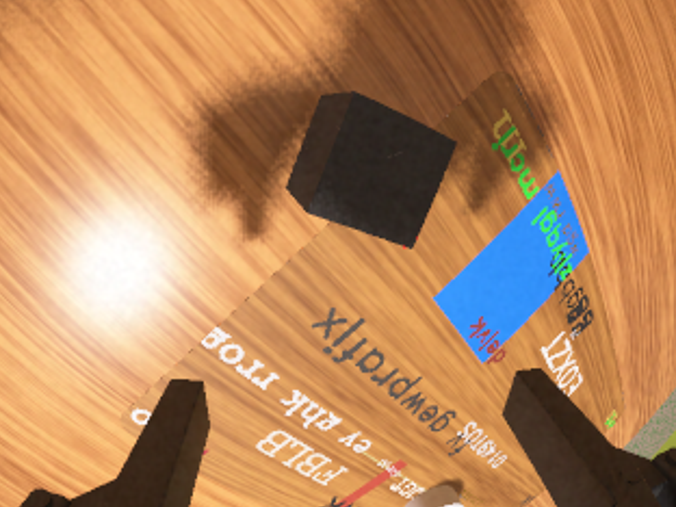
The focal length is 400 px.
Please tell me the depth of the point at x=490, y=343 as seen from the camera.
Approximately 20 centimeters.
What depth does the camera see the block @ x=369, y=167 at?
The depth is 11 centimeters.
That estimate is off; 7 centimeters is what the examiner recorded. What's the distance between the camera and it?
Using the given value, 7 centimeters.
